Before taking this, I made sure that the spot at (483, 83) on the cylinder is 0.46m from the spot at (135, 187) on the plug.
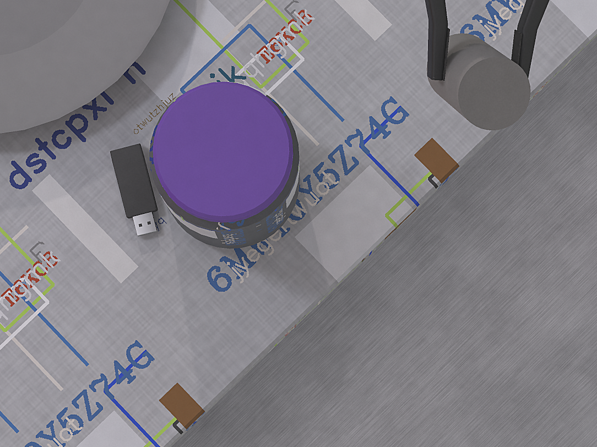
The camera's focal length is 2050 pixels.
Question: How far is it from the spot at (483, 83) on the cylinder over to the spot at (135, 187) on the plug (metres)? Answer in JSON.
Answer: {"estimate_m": 0.46}

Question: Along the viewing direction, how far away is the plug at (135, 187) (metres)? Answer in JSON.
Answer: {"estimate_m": 1.414}

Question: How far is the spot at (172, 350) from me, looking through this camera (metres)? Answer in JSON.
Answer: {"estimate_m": 1.411}

